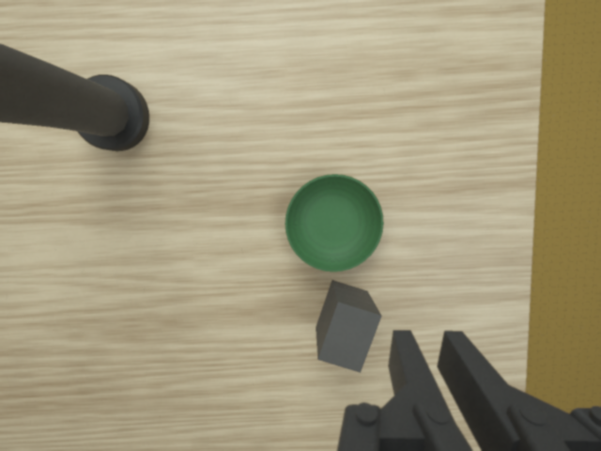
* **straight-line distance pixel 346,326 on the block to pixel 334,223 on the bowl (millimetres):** 131
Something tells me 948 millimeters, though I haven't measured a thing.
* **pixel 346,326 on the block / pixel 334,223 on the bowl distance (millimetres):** 131
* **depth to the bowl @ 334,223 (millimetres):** 412
